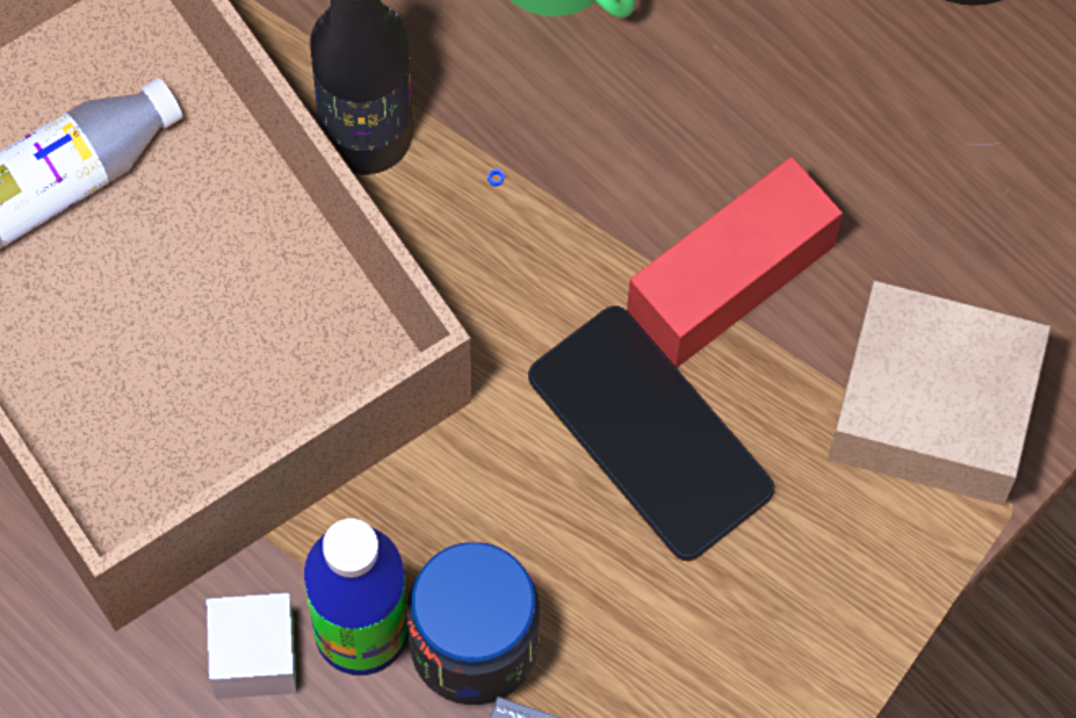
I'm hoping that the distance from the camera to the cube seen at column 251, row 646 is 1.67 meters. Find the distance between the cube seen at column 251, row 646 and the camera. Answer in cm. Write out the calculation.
Physical size ~ 4.9 cm
Edges: (210, 648), (293, 644)
Size in pixels = sqrt((293 - 210)**2 + (648 - 644)**2) = 83 px
Focal length ~ 3540 px
Distance from the camera = focal length * physical size / size in pixels = 3540 * 4.9 / 83 = 209.0 cm
